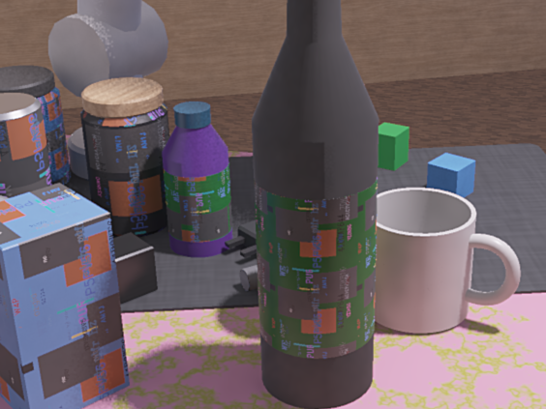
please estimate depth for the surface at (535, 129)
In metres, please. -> Around 3.354 metres.
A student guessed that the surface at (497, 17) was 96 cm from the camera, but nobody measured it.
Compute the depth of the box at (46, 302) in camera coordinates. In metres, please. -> Around 0.556 metres.
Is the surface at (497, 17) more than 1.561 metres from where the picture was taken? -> Yep.
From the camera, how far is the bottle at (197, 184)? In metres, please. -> Around 0.75 metres.
